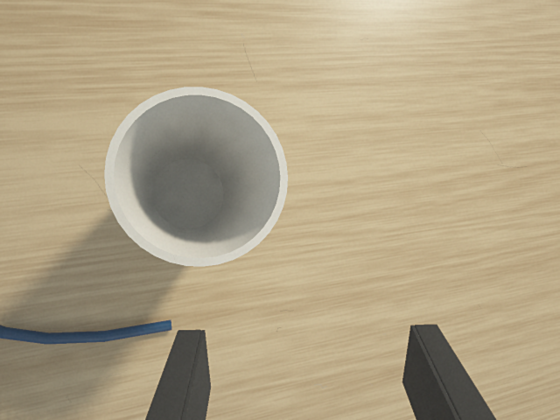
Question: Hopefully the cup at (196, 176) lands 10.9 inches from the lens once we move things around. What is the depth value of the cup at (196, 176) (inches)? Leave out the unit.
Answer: 9.4

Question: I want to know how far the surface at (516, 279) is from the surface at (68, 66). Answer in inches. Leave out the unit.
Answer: 12.8

